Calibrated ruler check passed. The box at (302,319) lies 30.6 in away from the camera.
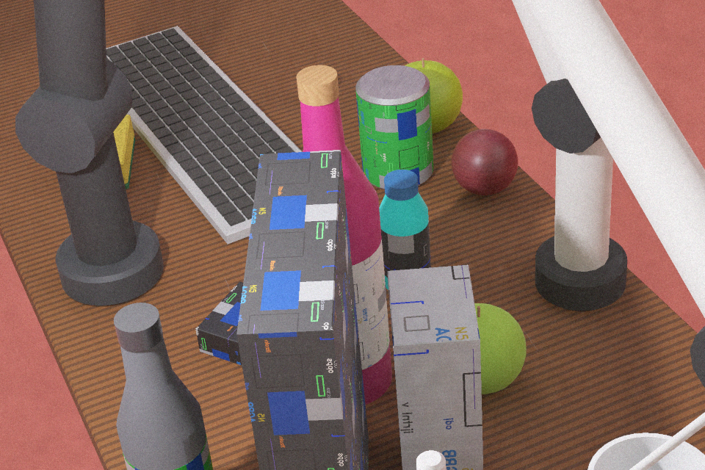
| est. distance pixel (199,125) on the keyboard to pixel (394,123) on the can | 10 in |
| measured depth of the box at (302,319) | 30.6 in |
